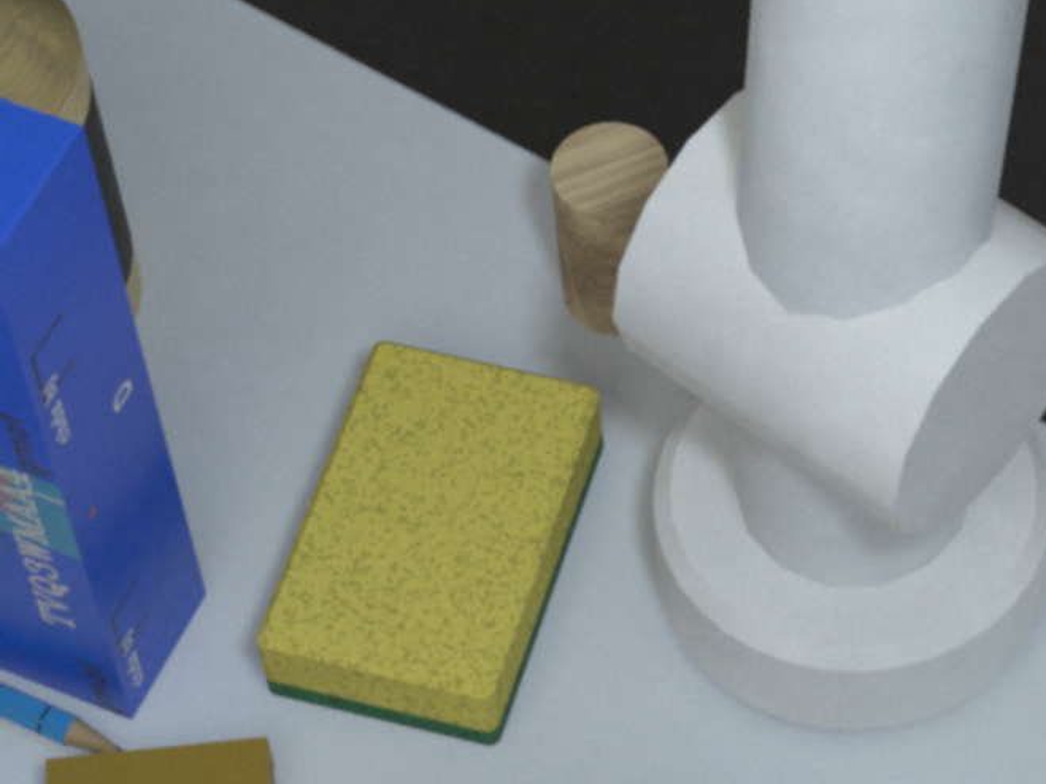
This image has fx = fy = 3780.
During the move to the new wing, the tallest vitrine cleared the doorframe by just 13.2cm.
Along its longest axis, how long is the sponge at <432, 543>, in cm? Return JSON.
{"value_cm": 8.9}
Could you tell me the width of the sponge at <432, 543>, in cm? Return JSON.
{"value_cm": 6}
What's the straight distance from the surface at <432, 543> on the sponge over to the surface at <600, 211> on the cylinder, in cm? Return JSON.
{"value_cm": 8.9}
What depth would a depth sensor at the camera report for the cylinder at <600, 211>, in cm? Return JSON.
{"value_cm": 89.5}
